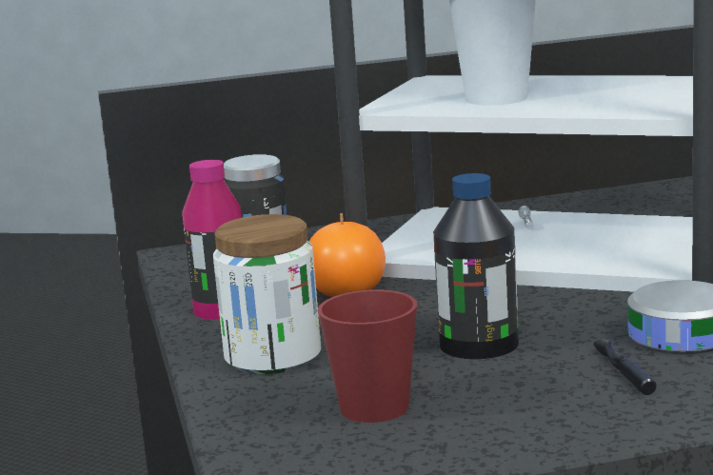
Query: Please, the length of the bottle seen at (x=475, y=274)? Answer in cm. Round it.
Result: Somewhere around 15 centimetres.
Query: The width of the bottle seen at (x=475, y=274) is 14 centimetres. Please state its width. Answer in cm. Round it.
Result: 14 centimetres, going by the figure you gave.
